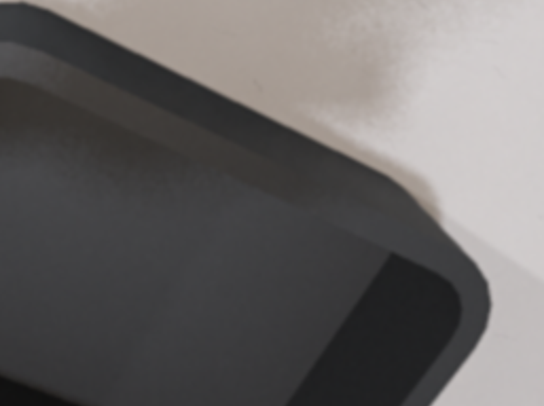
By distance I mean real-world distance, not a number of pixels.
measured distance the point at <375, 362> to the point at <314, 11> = 10.5 cm.
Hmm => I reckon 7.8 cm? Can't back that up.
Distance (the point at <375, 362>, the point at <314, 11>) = 10.5 cm.
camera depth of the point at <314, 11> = 24.7 cm.
